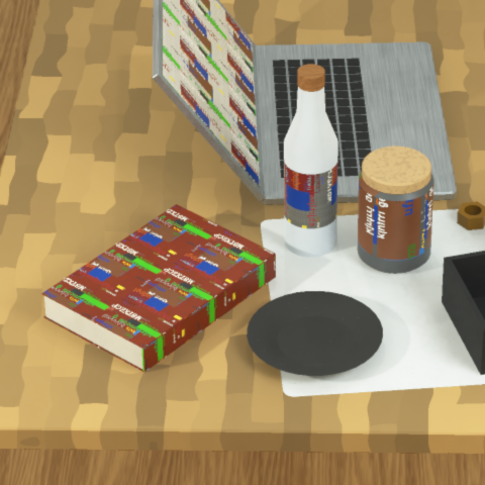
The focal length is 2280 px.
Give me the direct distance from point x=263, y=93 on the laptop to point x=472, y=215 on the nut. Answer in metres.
0.36 metres.

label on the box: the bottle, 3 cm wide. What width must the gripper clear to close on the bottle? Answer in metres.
0.03 metres.

